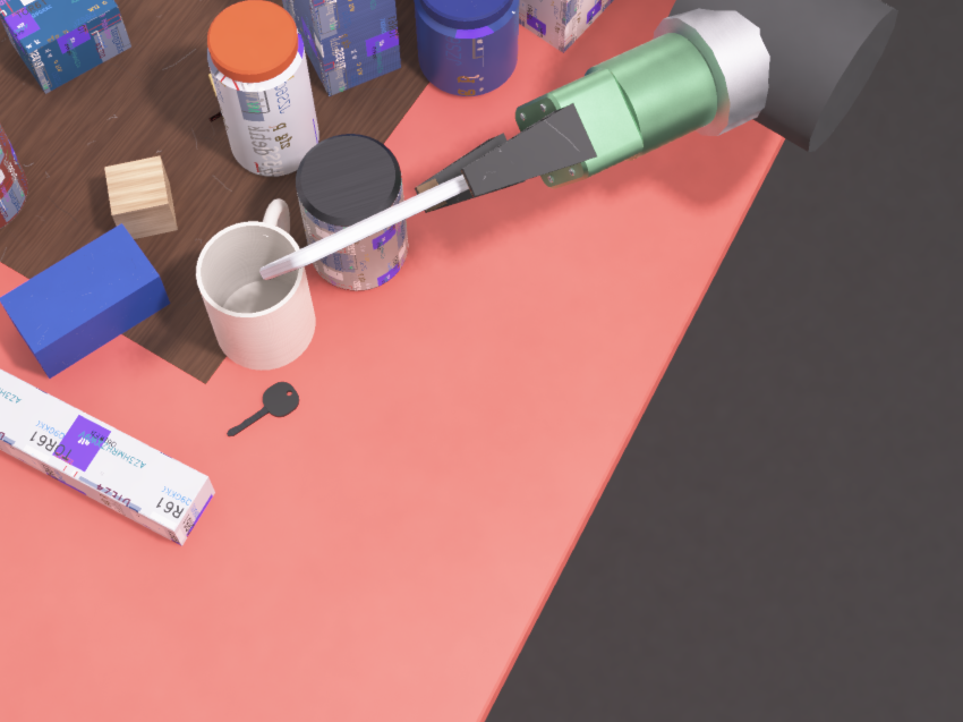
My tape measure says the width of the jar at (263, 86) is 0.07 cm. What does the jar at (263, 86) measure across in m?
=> Roughly 0.07 m. The 0.07 cm figure must have the wrong number or unit.
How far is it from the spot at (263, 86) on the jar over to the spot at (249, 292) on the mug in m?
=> 0.16 m
